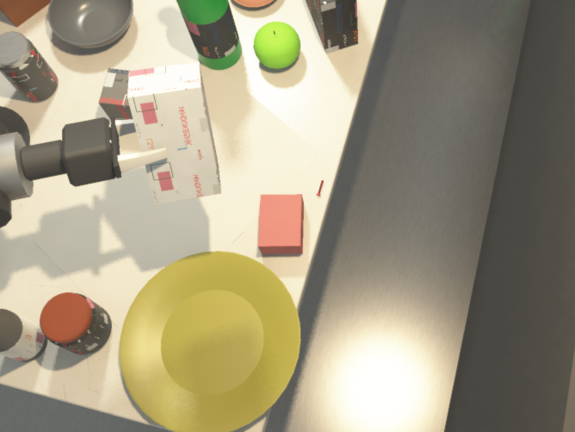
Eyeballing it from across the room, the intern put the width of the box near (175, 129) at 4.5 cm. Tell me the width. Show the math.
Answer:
Distance ≈ 98.5 cm
Edges: (139, 139), (210, 125)
Apparent span = √((210 - 139)² + (139 - 125)²) = 72 px
Focal length ≈ 810 px
True span = distance · apparent span / focal length = 98.5 · 72 / 810 = 8.8 cm
